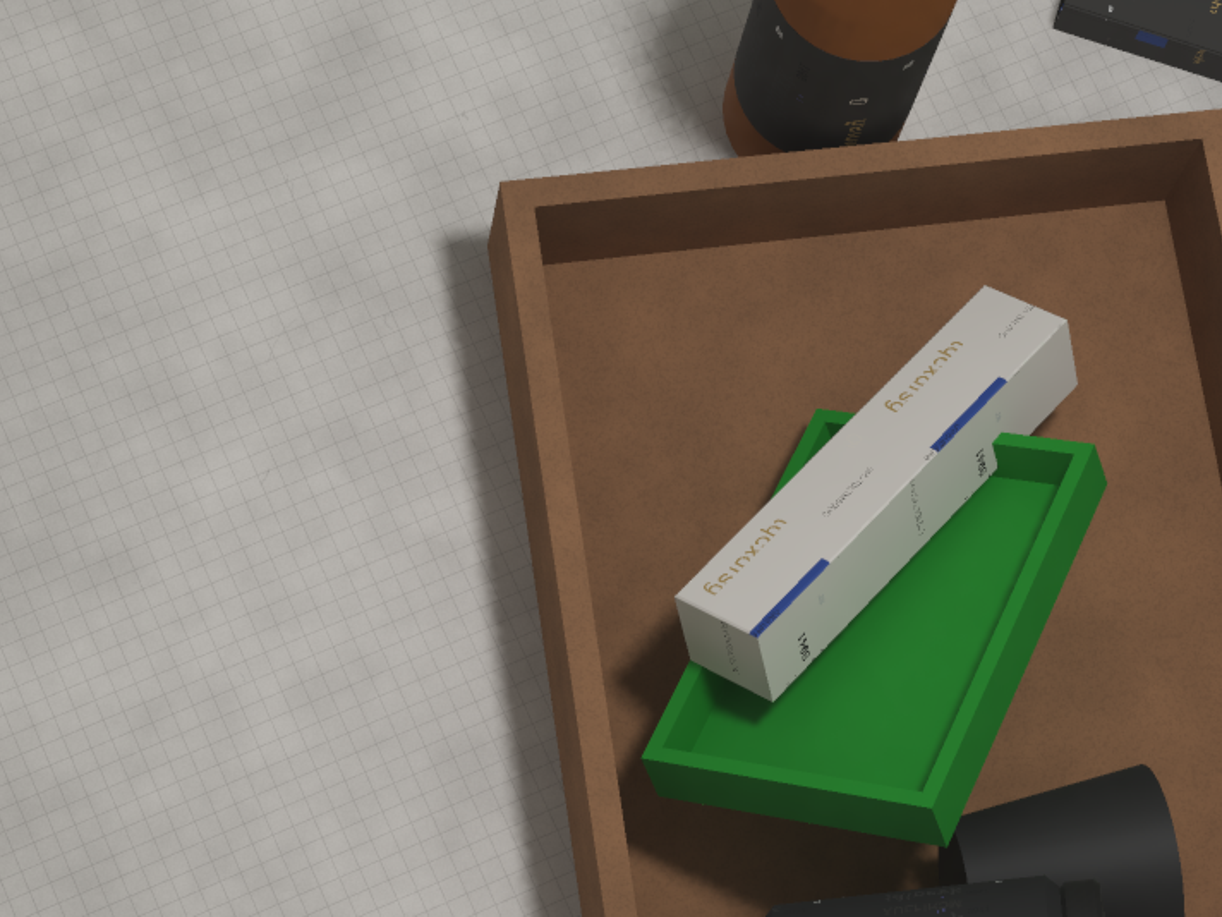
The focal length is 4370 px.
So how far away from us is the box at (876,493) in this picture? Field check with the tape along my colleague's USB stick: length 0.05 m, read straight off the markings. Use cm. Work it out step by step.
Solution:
Actual span ≈ 20.5 cm
Edges: (705, 667), (1054, 314)
Apparent span = √((1054 - 705)² + (667 - 314)²) = 496 px
Distance = focal length × actual span / apparent span = 4370 × 20.5 / 496 = 180.6 cm
